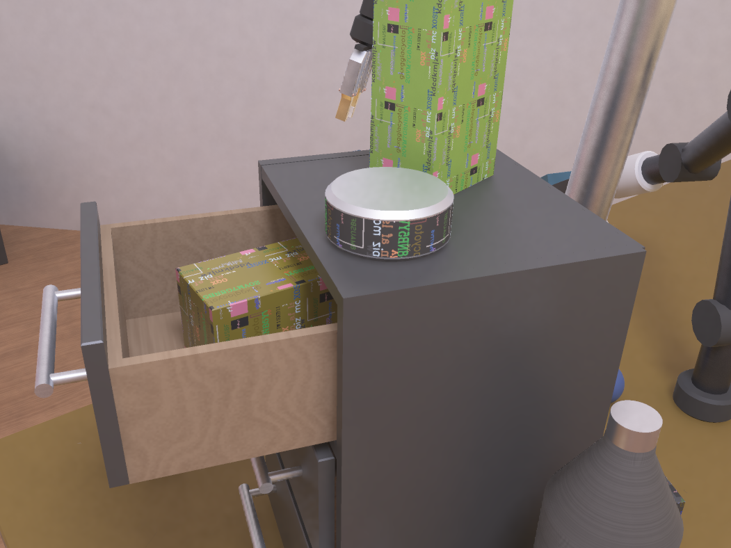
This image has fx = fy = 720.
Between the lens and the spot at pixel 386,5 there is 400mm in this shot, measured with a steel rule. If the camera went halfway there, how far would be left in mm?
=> 200 mm
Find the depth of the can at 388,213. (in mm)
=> 354 mm
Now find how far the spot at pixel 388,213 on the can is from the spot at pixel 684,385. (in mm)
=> 519 mm
